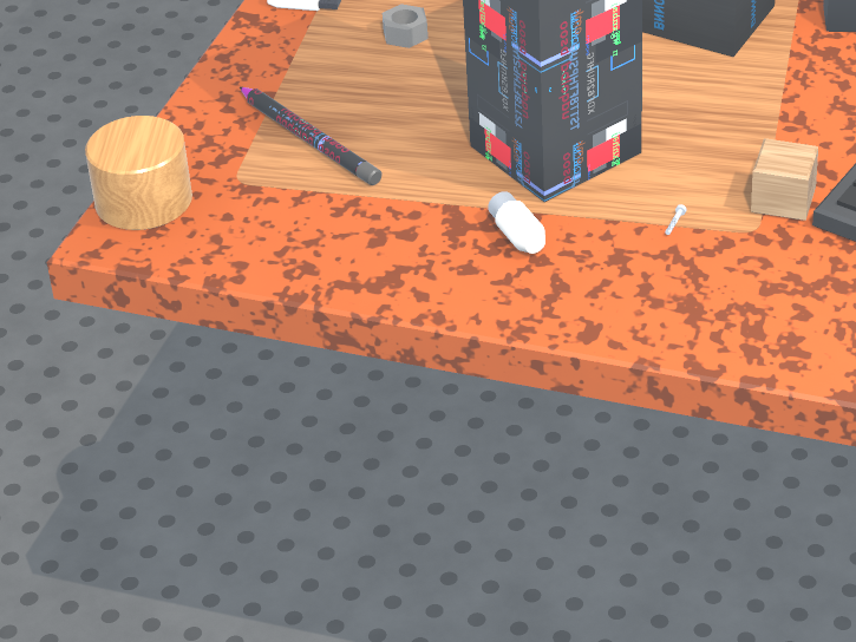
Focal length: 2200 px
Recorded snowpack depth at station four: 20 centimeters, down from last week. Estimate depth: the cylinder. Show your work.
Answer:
Actual size: about 5.2 cm
Edge pixels: (90, 180), (187, 165)
Size in pixels = sqrt((187 - 90)^2 + (180 - 165)^2) = 98 px
Depth = focal length * actual size / size in pixels = 2200 * 5.2 / 98 = 116.7 cm
